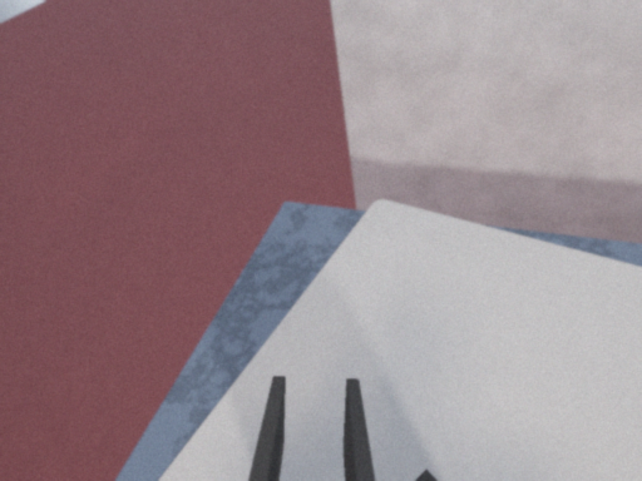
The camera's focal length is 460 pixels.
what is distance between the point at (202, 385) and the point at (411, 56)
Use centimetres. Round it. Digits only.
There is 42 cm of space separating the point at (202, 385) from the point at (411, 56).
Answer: 42
